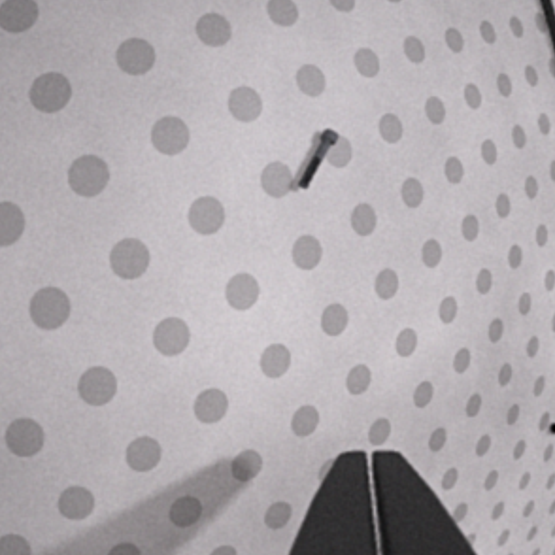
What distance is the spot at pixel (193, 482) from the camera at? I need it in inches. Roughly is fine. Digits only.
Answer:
5
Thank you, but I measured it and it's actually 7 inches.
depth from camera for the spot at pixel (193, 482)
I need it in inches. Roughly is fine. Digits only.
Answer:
7
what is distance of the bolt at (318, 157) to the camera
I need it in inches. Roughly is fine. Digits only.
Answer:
7
